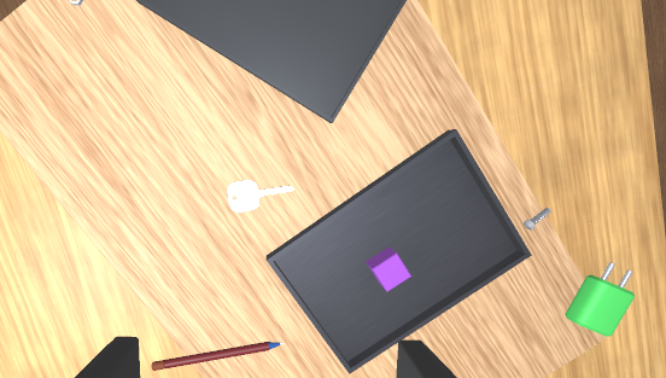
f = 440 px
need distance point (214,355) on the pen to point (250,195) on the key 15.3 centimetres
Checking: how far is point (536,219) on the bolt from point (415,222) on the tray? 10.8 centimetres
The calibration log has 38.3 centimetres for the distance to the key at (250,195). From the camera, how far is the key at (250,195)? 38.3 centimetres
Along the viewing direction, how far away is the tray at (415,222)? 41.3 centimetres
